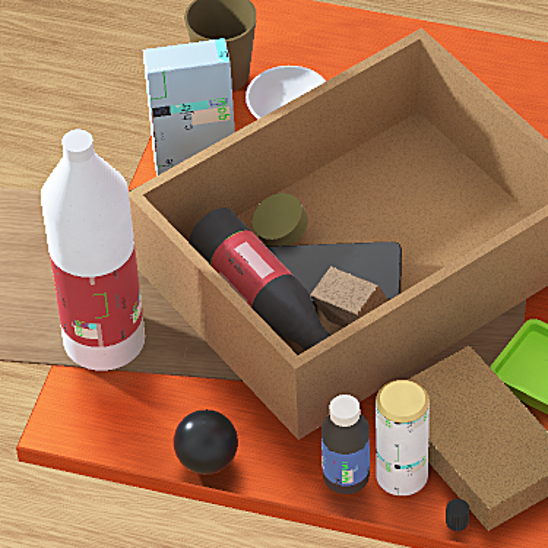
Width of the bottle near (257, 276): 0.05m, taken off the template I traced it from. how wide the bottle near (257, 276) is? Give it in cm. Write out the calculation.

Actual size = 5.0 cm, as given
No estimate is needed, so the answer is 5.0 cm.
